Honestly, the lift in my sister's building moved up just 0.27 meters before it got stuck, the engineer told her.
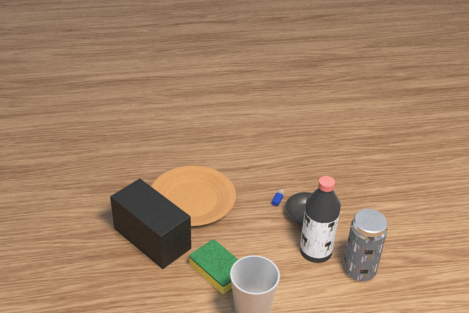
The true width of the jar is 0.07 meters.
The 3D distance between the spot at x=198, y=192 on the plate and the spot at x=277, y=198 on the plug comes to 0.18 meters.
